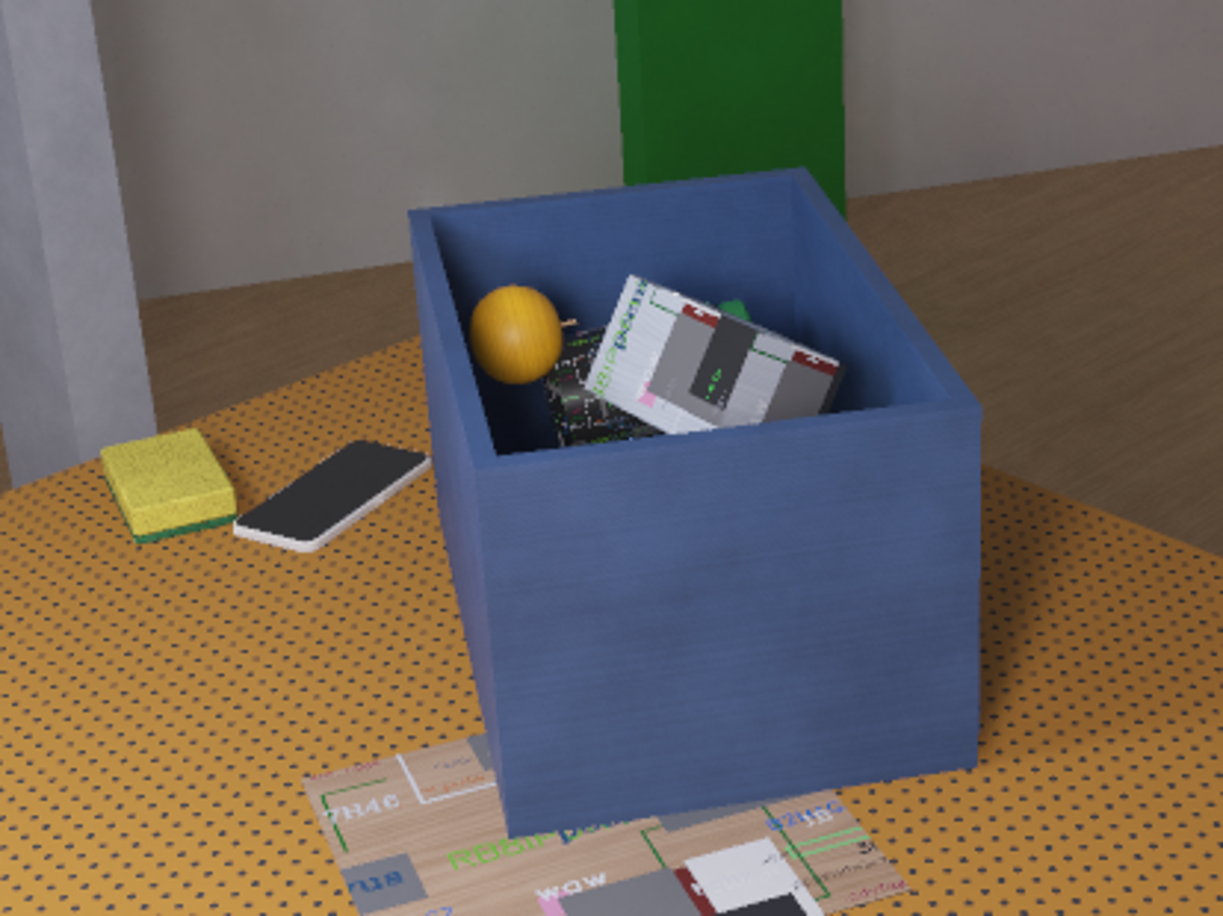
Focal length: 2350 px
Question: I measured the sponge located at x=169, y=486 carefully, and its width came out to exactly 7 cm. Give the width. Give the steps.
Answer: Physical size = 7.0 cm (as stated)
Answer: 7.0 cm
